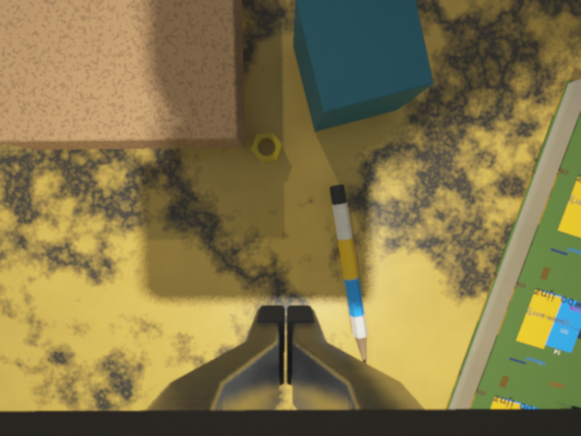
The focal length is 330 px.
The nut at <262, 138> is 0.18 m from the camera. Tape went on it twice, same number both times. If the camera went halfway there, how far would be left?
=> 0.09 m
